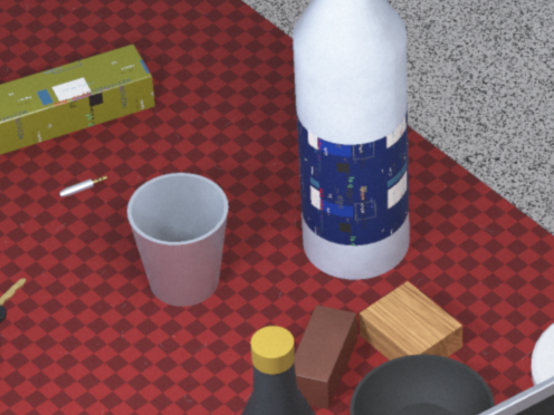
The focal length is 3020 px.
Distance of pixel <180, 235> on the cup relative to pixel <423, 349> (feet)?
About 0.8 feet.
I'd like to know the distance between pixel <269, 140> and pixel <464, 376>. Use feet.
About 1.1 feet.
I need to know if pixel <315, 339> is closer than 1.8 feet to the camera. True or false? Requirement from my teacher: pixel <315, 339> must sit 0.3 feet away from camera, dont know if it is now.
False.
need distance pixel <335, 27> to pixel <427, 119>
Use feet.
About 4.3 feet.
